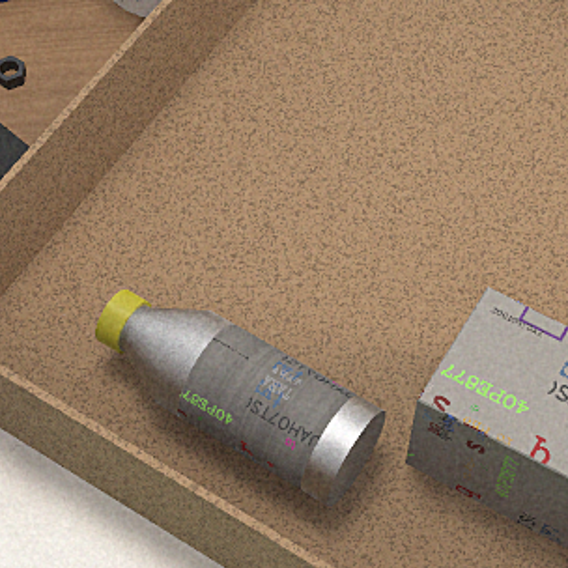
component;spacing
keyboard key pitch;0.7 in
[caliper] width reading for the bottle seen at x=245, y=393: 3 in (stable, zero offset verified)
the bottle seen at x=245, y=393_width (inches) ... 3
